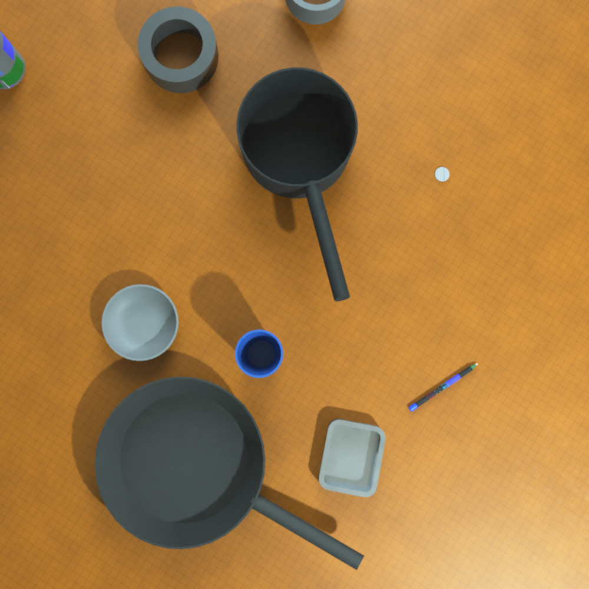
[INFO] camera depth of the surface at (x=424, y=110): 119.8 cm.
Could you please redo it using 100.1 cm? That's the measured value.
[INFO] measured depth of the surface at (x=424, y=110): 100.1 cm.
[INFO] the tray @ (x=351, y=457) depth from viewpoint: 96.2 cm.
